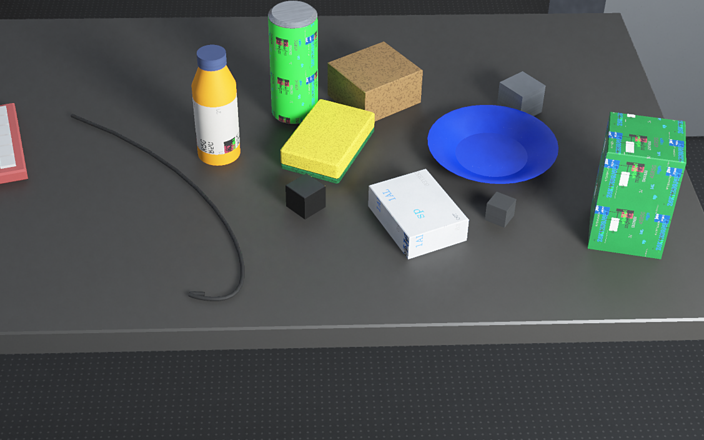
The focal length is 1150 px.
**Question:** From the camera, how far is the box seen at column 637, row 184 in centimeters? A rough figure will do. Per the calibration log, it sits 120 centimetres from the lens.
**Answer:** 120 centimetres

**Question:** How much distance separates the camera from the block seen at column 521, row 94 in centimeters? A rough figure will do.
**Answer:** 142 centimetres

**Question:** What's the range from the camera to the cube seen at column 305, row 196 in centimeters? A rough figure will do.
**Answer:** 128 centimetres

